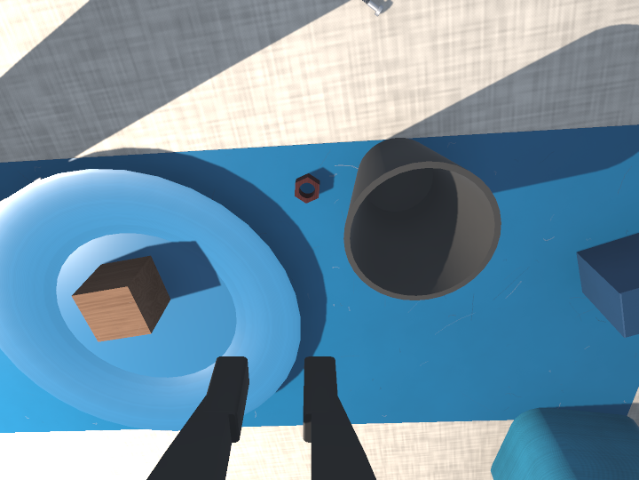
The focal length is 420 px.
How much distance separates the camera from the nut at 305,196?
about 11.1 inches
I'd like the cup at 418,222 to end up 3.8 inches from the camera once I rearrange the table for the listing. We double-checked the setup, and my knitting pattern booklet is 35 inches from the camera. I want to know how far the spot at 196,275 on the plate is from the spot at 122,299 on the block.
about 2.1 inches
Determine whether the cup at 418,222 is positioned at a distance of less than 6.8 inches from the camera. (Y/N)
N
